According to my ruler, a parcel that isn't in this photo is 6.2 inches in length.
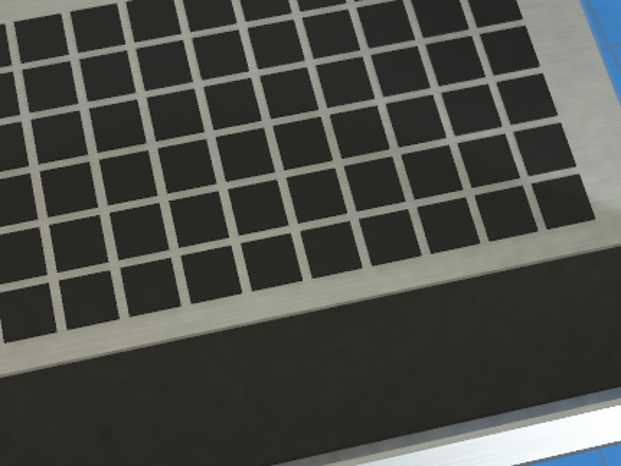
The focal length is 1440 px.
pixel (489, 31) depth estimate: 19 inches
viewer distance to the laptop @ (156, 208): 17.7 inches
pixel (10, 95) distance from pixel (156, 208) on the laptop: 2.5 inches
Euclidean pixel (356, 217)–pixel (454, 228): 1.2 inches
